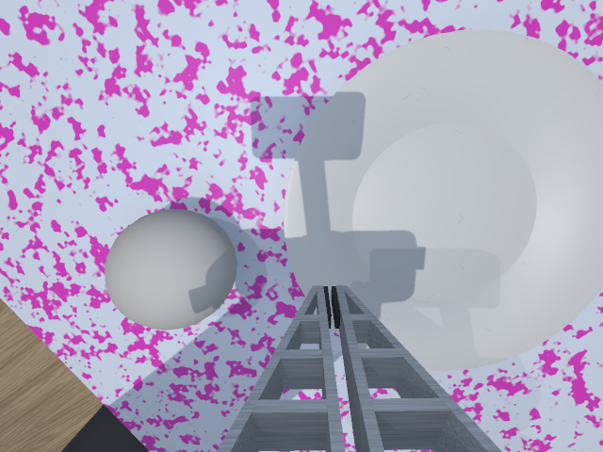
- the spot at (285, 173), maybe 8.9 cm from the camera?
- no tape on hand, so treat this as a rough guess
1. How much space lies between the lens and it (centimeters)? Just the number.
17.3
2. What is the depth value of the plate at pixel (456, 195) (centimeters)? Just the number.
16.7
